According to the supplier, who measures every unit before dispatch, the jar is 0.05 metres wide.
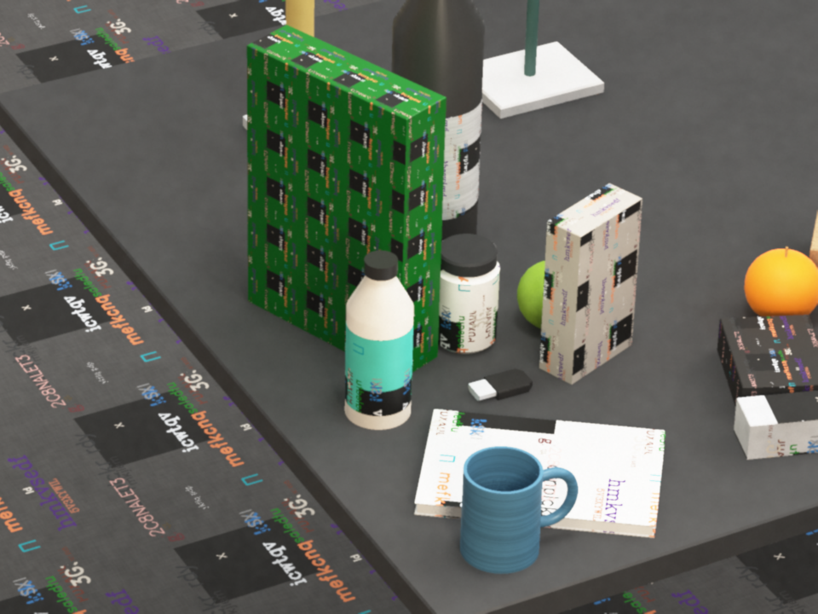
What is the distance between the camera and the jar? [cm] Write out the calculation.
Real span = 5.0 cm, as given
Endpoints: (439, 292), (497, 294)
Span in the image = √((497 - 439)² + (294 - 292)²) = 58 px
Focal length ≈ 3380 px
Distance = focal length · real span / span in the image = 3380 · 5.0 / 58 = 291.4 cm
